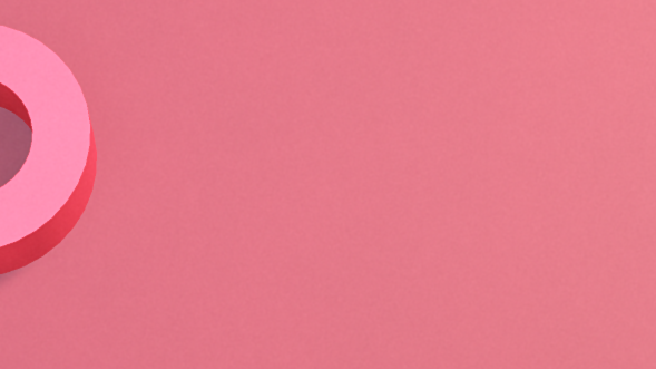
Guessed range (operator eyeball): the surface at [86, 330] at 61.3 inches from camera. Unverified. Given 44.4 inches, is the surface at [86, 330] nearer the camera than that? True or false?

True

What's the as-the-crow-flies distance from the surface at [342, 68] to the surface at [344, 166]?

1 inch or so.

